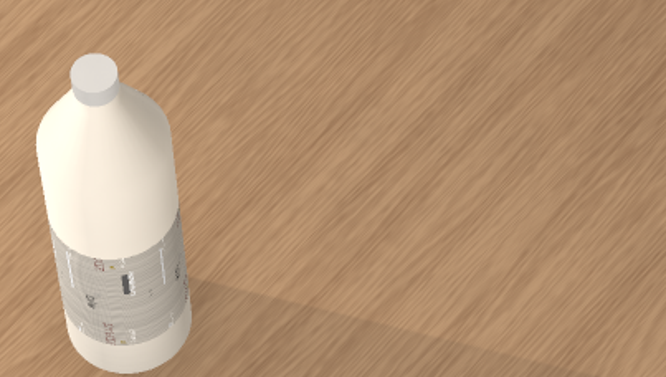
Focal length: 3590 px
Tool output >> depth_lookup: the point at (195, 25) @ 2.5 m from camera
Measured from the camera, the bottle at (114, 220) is 2.19 m away.
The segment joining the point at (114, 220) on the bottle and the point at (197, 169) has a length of 0.25 m.
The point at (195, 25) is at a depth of 2.5 m.
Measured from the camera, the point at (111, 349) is 2.33 m away.
